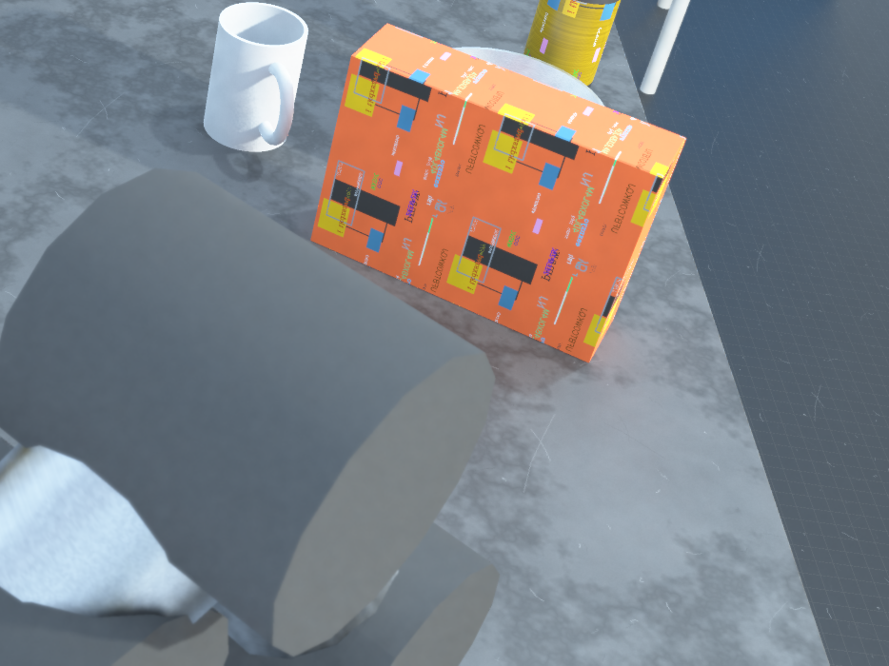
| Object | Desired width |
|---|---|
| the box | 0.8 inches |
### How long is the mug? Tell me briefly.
It measures roughly 4.4 inches.

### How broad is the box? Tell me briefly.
My estimate is 8.3 inches.

